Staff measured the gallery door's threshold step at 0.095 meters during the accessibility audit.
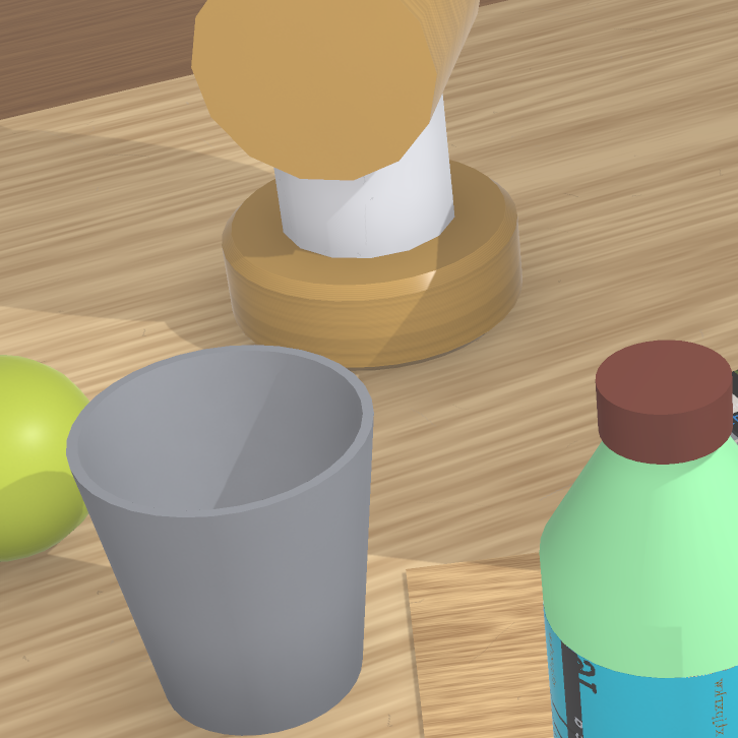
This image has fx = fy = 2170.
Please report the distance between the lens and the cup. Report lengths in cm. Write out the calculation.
Actual size ≈ 7.2 cm
Endpoints: (121, 588), (370, 483)
Size in pixels = sqrt((370 - 121)^2 + (588 - 483)^2) = 270 px
Depth = focal length * actual size / size in pixels = 2170 * 7.2 / 270 = 57.9 cm
